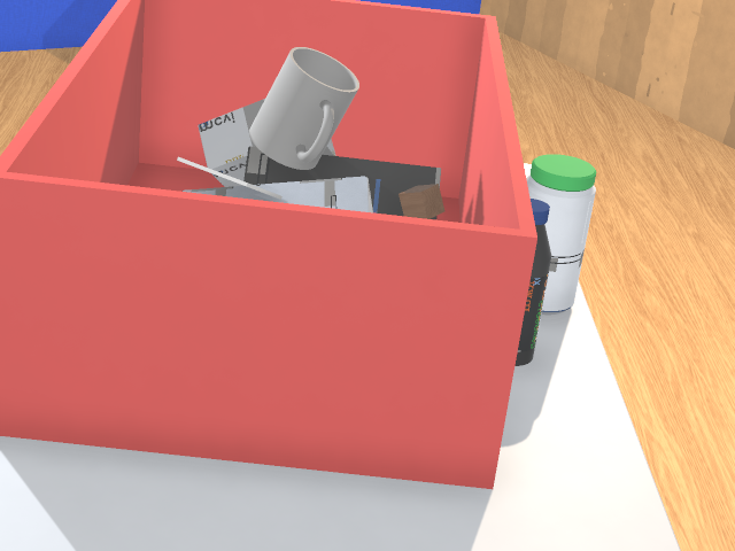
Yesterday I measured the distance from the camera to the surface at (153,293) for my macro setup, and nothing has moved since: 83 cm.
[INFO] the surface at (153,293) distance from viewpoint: 83 cm
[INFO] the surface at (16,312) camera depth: 83.9 cm
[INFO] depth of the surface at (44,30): 373.3 cm
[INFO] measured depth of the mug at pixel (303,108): 108.2 cm
